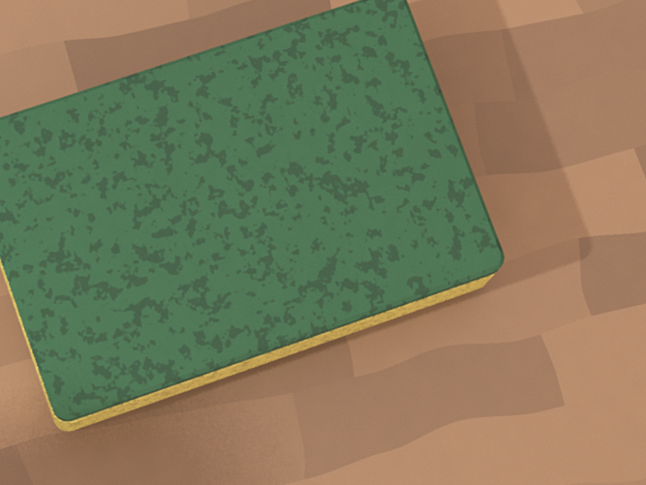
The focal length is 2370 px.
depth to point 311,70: 555 millimetres
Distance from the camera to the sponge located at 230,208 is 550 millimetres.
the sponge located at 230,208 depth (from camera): 550 millimetres
